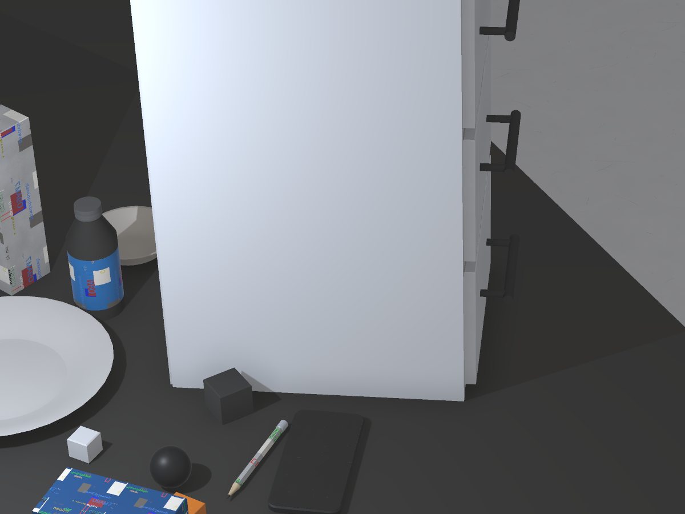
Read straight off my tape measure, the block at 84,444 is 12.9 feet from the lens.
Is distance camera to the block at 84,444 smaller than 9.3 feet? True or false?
false
